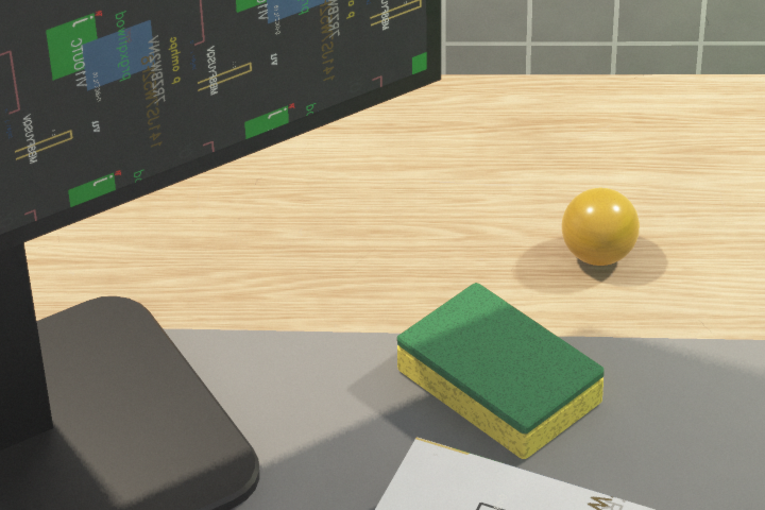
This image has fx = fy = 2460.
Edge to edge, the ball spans 0.04 metres.
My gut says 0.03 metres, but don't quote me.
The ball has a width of 0.04 metres.
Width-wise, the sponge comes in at 0.07 metres.
